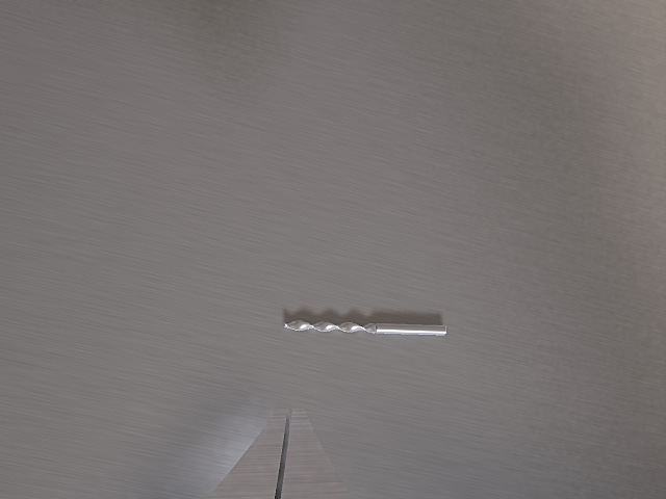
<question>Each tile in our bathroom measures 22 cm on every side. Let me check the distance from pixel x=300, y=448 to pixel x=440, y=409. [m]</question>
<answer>Roughly 0.114 metres.</answer>
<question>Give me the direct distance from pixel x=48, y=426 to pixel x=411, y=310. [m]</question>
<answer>Roughly 0.128 metres.</answer>
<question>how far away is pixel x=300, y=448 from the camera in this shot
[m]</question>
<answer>Roughly 0.101 metres.</answer>
